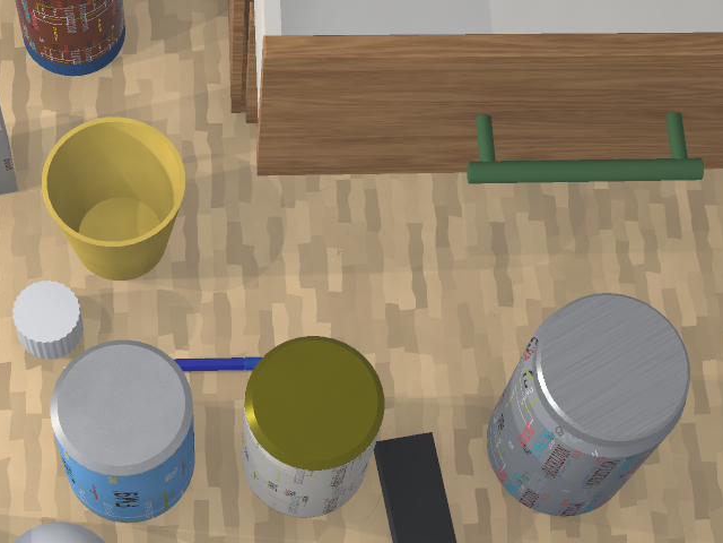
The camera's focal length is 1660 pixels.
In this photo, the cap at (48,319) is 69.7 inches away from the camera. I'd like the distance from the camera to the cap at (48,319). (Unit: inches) 69.7 inches
